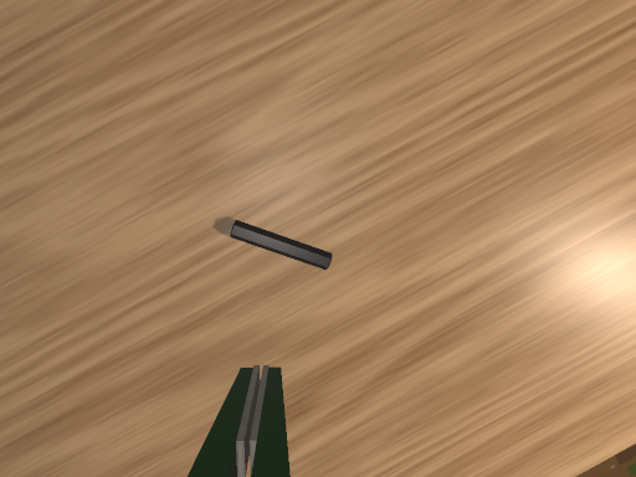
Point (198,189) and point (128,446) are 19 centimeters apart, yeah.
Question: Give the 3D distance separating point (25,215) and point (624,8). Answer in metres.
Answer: 0.418 m.

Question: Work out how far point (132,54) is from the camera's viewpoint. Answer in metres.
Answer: 0.263 m.

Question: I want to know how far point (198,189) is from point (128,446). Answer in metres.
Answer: 0.19 m.

